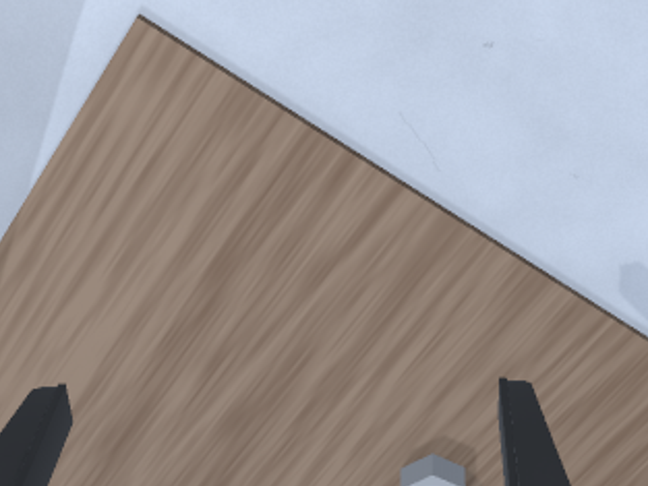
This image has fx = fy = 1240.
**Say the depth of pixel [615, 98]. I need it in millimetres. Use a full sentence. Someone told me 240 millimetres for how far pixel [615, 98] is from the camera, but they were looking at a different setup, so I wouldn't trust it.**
Along the camera's viewing axis, pixel [615, 98] is 312 millimetres out.

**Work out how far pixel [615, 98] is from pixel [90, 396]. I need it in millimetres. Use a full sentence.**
In the real scene, pixel [615, 98] and pixel [90, 396] are separated by 173 millimetres, point to point.

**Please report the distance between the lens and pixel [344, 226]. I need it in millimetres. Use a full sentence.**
The camera sees pixel [344, 226] at a depth of 334 millimetres.

